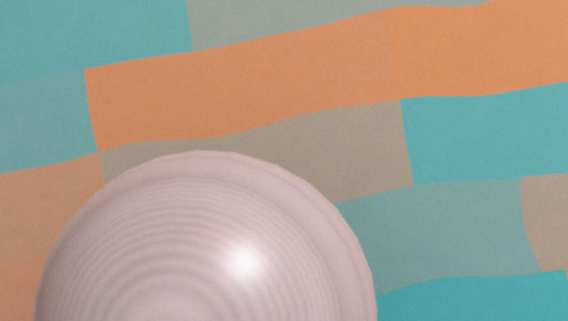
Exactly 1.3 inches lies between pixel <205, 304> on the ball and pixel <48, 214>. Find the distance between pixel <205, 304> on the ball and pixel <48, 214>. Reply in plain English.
Straight line: 1.3 inches.
